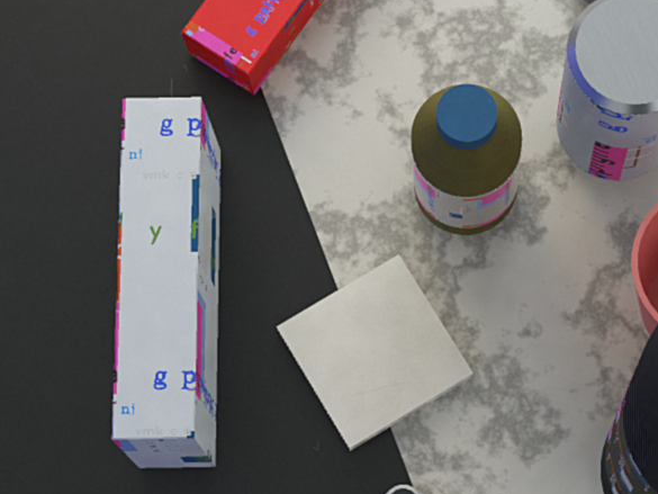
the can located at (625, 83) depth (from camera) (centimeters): 100.9
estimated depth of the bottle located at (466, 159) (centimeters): 102.2
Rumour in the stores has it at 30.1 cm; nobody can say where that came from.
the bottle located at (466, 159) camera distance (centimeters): 102.2
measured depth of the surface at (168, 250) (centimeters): 103.3
